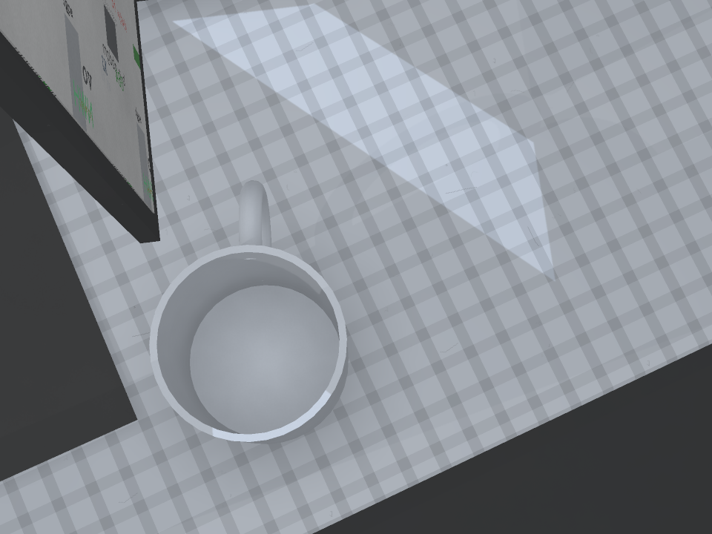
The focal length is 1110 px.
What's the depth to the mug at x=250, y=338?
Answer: 21.2 in
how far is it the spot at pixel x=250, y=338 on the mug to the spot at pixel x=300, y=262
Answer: 3.8 in
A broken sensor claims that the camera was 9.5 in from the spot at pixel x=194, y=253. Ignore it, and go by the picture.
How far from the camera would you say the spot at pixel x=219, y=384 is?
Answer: 21.1 in
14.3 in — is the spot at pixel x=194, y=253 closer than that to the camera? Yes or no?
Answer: no
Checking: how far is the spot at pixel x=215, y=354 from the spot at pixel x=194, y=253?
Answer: 2 in
